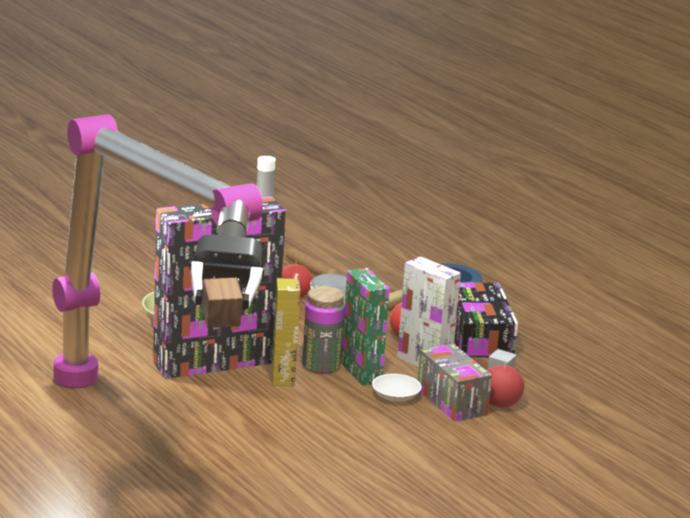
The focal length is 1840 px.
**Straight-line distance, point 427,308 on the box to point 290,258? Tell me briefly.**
It's about 49 cm.

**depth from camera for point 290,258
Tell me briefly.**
Looks like 353 cm.

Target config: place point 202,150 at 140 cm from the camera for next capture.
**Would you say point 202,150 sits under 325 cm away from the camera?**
no

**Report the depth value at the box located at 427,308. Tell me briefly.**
I'd estimate 311 cm.

